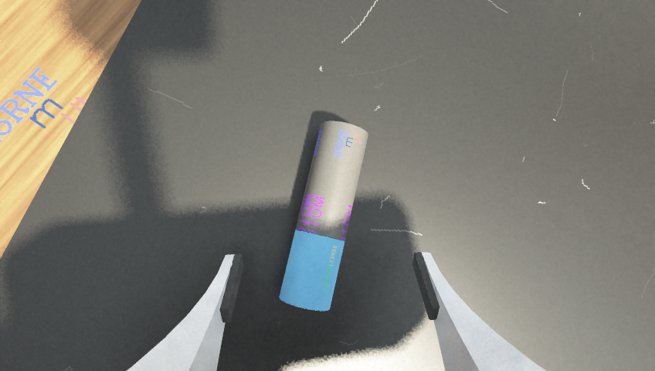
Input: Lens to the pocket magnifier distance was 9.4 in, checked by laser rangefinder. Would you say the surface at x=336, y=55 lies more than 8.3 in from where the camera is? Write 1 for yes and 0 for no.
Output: 0
